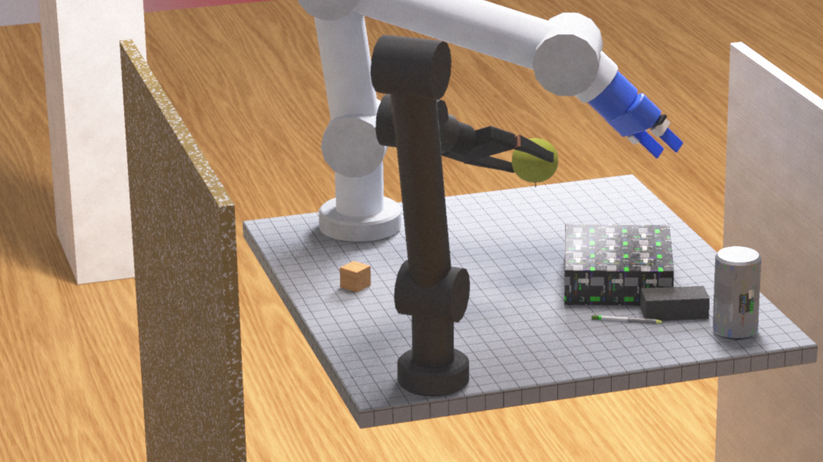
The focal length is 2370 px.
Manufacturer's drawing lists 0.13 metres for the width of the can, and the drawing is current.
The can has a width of 0.13 metres.
